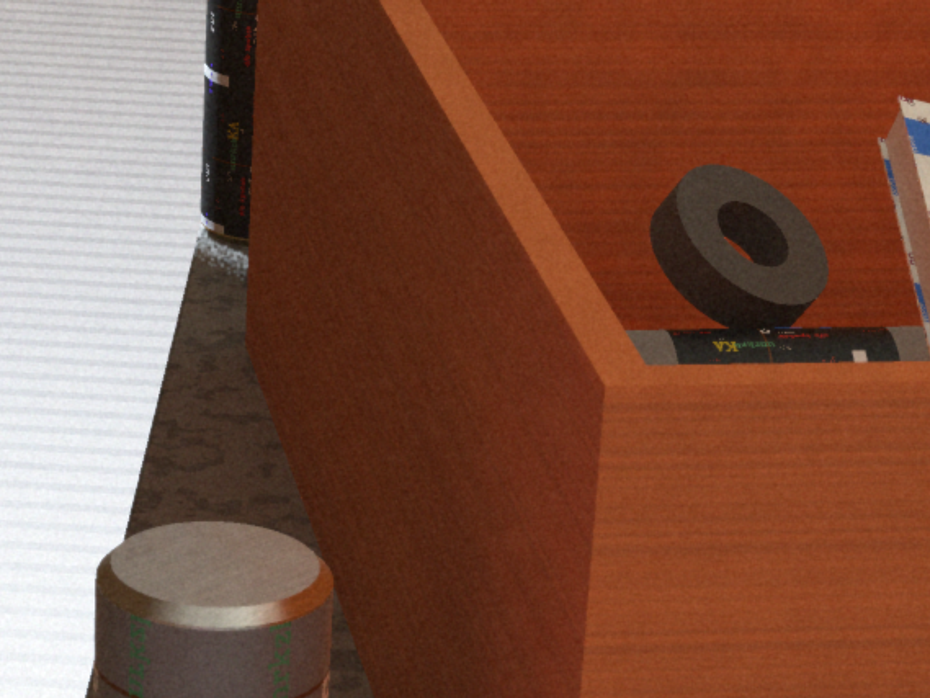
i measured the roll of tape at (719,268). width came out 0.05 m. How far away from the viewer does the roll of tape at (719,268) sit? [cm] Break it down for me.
Real size = 5.0 cm (given)
Opposite edges: (675, 187), (801, 313)
Size in the image = √((801 − 675)² + (313 − 187)²) = 178 px
Focal length ≈ 3770 px
Depth = focal length × real size / size in the image = 3770 × 5.0 / 178 = 105.9 cm
